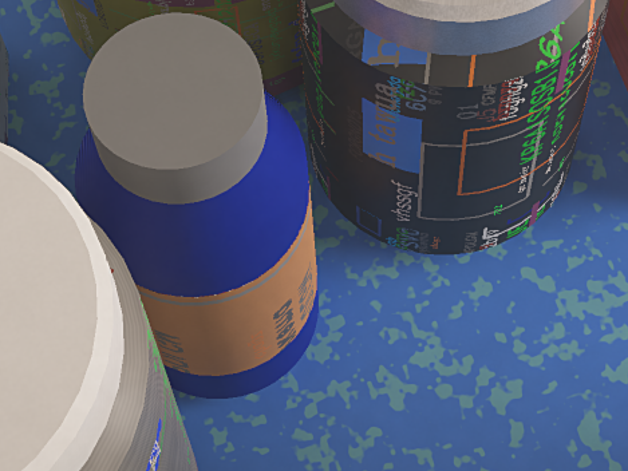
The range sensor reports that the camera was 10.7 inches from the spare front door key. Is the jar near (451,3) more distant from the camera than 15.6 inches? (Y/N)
N

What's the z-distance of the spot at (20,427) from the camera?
9.1 inches

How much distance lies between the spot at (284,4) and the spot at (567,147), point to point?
2.6 inches

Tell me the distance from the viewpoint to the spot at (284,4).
13.6 inches

